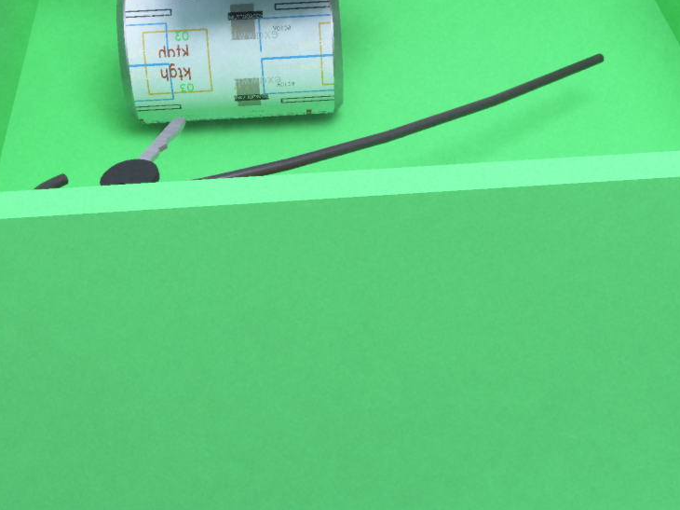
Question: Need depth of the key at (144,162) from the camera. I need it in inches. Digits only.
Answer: 20.2

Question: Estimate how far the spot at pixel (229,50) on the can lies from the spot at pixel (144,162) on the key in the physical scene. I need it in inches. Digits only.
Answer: 4.5

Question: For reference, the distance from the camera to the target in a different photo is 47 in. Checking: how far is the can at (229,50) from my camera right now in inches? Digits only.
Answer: 23.9

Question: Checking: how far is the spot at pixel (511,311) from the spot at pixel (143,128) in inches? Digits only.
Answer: 13.6

